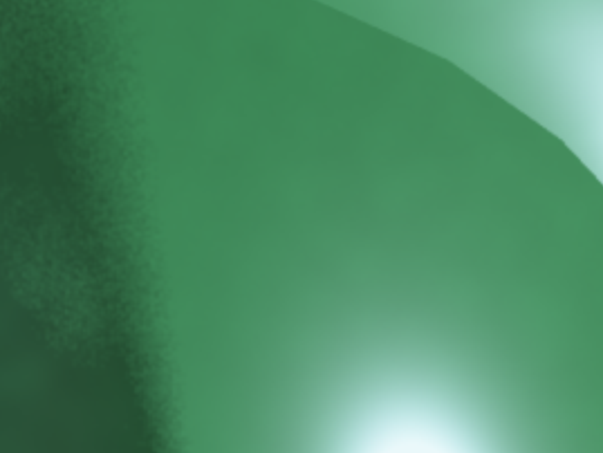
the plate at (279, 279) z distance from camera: 9.5 cm
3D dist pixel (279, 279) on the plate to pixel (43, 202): 2.3 cm
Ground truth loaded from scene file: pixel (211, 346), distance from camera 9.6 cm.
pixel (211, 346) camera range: 9.6 cm
